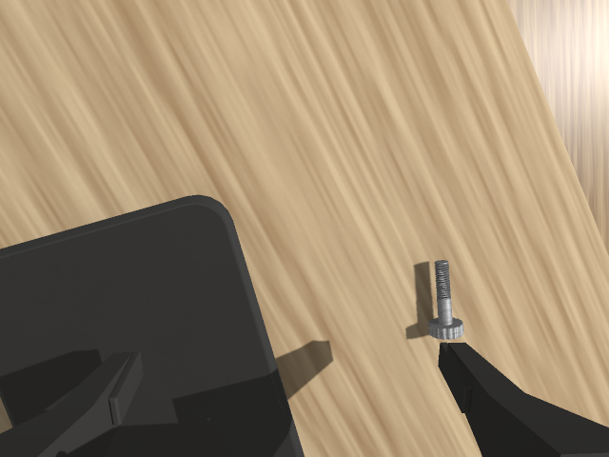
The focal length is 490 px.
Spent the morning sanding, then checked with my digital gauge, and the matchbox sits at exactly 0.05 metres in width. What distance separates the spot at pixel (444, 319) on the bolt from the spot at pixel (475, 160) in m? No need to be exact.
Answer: 0.05 metres
